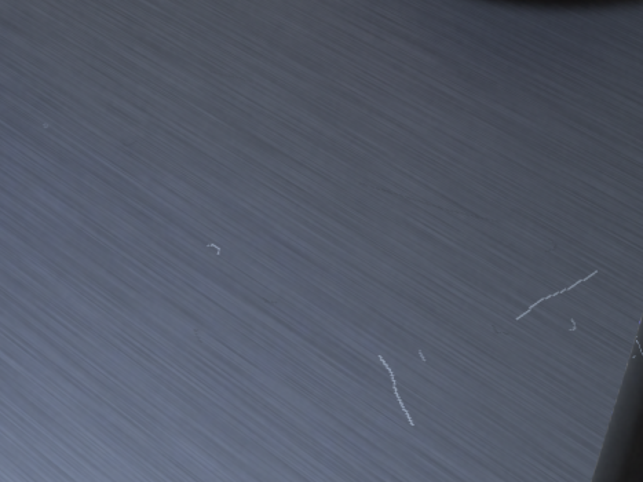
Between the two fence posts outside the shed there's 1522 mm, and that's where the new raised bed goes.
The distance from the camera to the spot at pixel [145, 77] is 641 mm.
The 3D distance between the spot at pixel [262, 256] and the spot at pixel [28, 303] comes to 67 mm.
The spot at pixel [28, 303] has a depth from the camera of 554 mm.
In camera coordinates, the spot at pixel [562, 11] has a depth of 656 mm.
